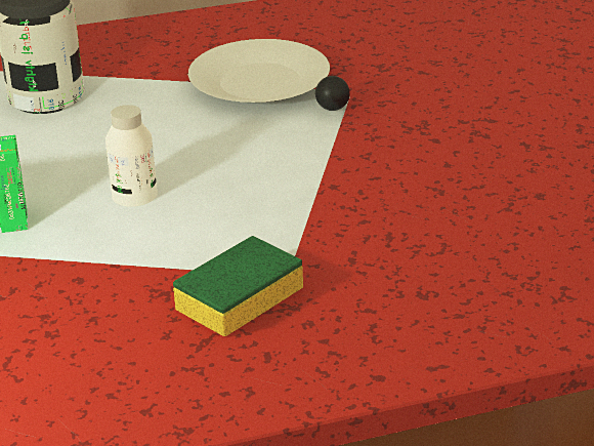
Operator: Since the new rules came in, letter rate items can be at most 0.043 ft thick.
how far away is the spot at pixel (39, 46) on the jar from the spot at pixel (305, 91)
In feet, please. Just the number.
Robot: 1
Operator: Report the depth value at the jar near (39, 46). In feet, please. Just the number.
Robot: 5.6
